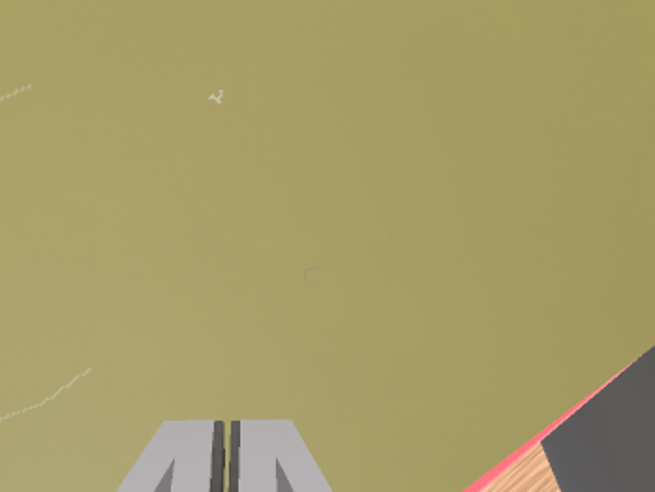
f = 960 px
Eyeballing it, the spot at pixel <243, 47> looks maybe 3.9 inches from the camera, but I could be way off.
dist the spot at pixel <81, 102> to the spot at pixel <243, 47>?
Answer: 0.8 inches
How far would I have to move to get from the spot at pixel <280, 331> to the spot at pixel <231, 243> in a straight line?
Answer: 0.6 inches
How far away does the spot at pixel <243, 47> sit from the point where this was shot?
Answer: 4.4 inches
